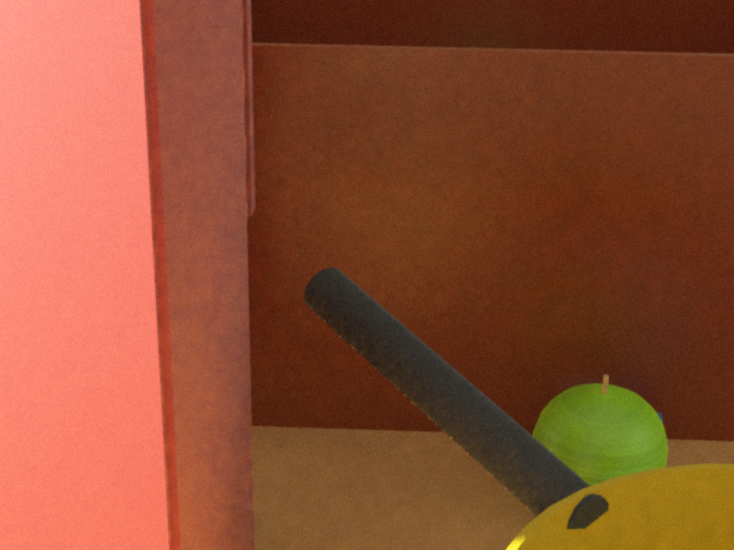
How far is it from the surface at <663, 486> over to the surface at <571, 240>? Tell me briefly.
Estimated: 22.6 cm.
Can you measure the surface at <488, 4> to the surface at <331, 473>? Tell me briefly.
Looks like 37 cm.
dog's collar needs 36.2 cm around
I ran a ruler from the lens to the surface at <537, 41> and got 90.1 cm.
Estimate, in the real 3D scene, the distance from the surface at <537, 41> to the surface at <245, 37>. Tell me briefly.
I get 36.4 cm.
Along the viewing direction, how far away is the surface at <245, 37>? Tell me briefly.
The camera is 58.6 cm from the surface at <245, 37>.
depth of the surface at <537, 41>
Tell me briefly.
From what you told me, 90.1 cm.
